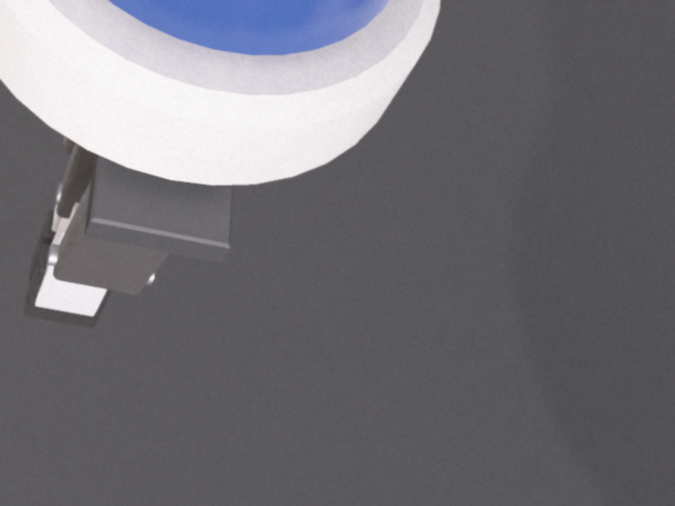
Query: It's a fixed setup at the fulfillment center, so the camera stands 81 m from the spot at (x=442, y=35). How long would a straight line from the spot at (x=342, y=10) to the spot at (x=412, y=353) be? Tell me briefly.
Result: roughly 51.2 centimetres
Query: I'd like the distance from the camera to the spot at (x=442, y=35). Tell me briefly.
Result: Roughly 81.1 centimetres. The 81 m figure must have the wrong number or unit.
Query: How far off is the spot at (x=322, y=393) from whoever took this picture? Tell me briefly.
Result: It's about 70.8 centimetres away.
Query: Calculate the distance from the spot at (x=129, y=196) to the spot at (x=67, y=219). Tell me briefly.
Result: Around 7.3 centimetres, point to point.
